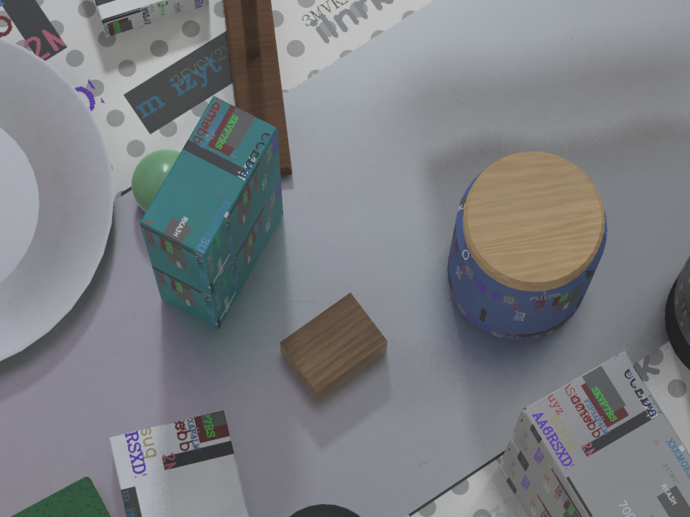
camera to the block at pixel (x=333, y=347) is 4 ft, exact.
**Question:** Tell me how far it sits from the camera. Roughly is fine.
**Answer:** No need to estimate: it's 4 ft.

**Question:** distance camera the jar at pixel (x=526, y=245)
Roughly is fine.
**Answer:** That's 4 ft.

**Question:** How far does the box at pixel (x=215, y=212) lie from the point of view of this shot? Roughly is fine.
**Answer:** That's 4 ft.

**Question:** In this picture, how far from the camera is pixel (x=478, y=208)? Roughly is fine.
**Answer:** The camera is 4 ft from pixel (x=478, y=208).

